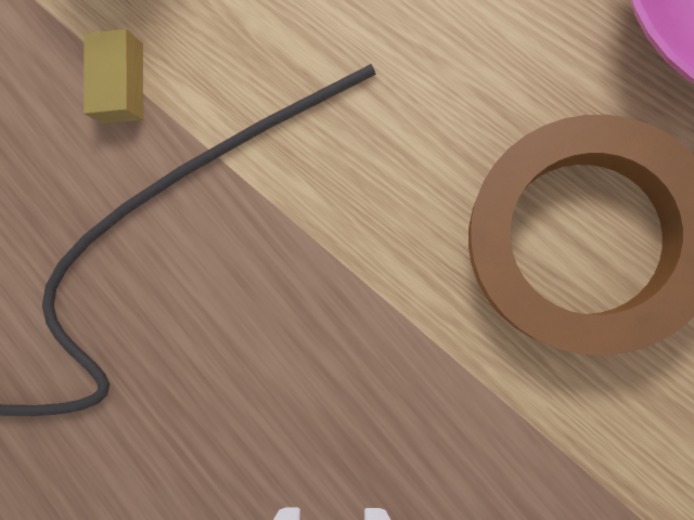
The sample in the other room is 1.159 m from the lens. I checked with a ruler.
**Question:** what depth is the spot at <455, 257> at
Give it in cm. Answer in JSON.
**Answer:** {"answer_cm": 29.5}

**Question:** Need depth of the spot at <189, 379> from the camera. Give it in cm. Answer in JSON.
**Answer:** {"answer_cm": 31.3}

